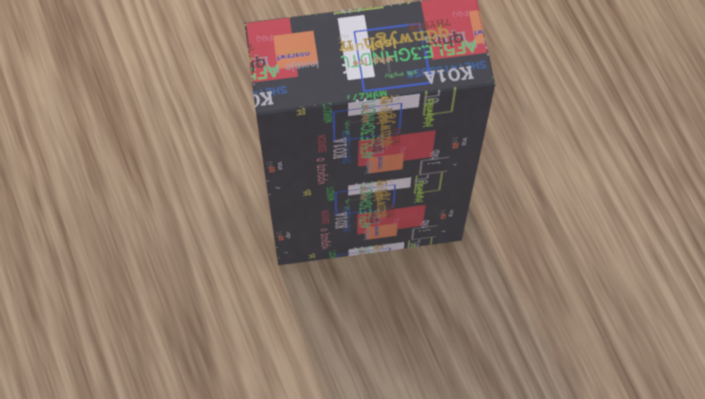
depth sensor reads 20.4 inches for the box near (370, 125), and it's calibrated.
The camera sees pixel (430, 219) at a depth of 24.4 inches.
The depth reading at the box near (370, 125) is 20.4 inches.
